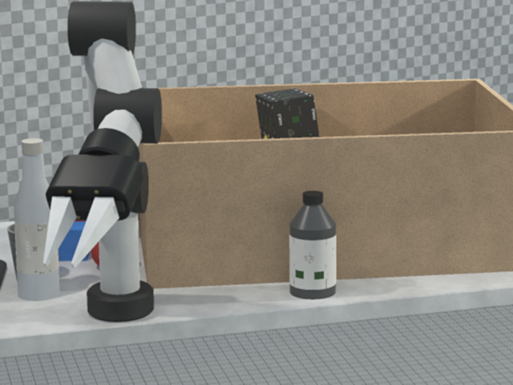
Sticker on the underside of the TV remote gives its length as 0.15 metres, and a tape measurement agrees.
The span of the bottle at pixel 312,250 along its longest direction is 0.16 metres.
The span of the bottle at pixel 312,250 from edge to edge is 0.07 metres.
